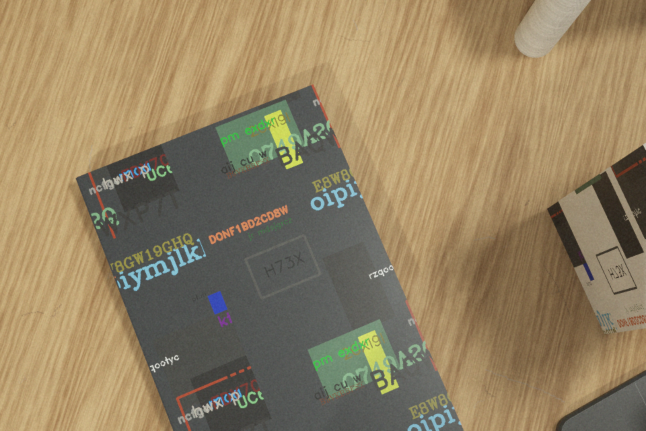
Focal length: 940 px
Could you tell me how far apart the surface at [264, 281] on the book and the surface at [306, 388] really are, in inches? 2.5 inches
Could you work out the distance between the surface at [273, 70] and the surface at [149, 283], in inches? 5.7 inches
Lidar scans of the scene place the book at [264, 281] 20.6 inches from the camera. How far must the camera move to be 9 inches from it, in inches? 11.6 inches
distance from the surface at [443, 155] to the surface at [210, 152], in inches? 5.3 inches
